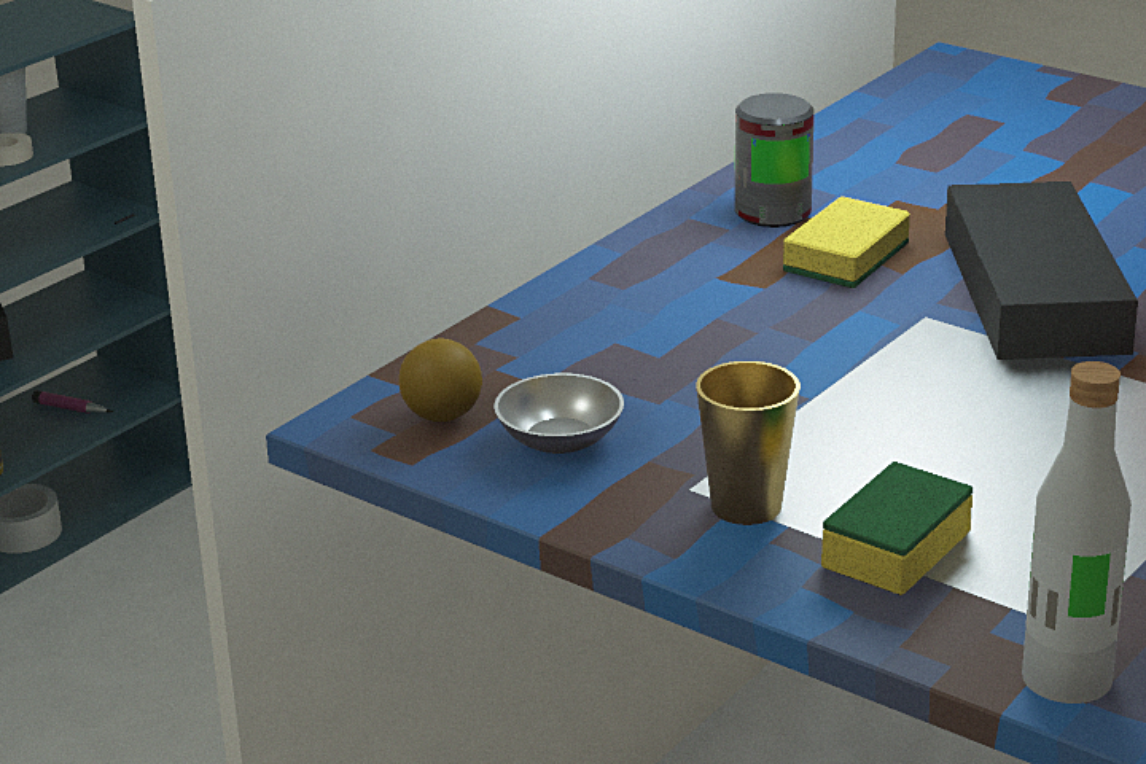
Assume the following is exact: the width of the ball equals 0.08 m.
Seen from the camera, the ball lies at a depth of 2.2 m.
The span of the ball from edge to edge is 0.08 m.
